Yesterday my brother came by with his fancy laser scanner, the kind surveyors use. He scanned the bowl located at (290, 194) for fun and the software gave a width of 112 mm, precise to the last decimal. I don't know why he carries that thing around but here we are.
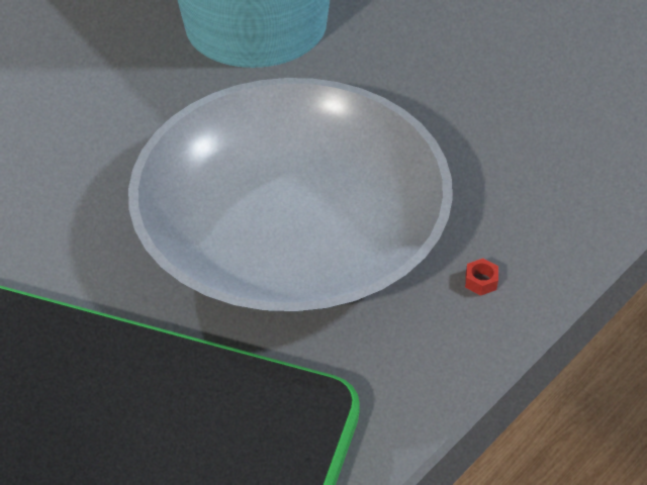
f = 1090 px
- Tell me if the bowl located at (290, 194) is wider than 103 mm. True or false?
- true
